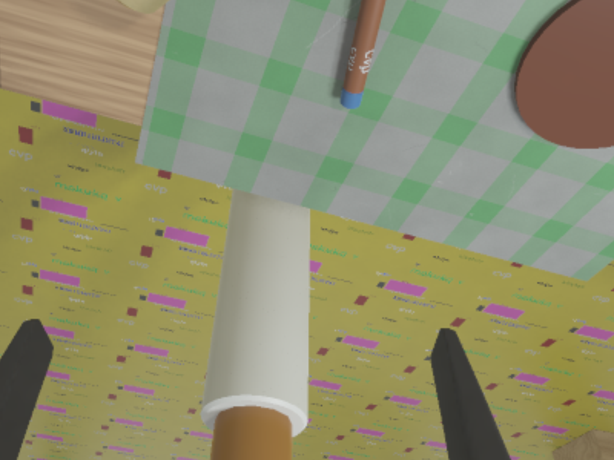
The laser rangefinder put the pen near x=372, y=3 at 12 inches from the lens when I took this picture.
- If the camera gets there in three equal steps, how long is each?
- Going by the figure you gave, it's 4 inches.
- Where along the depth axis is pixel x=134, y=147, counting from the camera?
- Depth: 58 inches.
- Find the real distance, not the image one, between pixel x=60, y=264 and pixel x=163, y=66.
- I get 65.9 inches.
